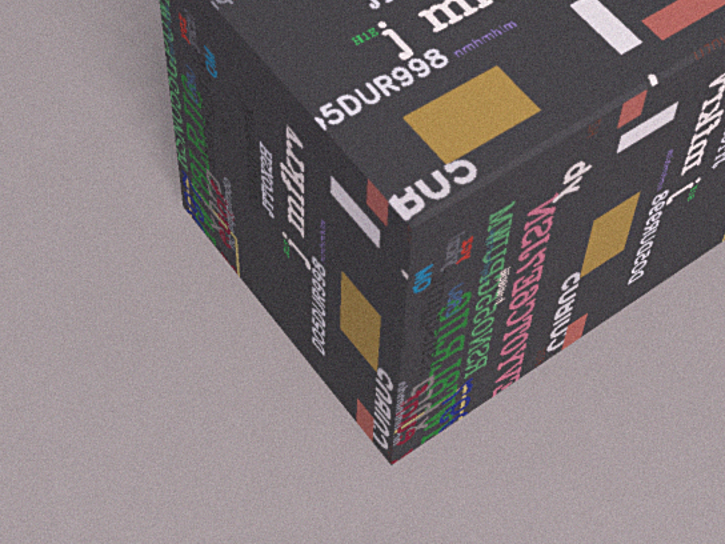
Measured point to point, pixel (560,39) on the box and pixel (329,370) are 7.4 centimetres apart.
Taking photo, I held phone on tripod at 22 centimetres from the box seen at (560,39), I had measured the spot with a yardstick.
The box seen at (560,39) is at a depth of 22 centimetres.
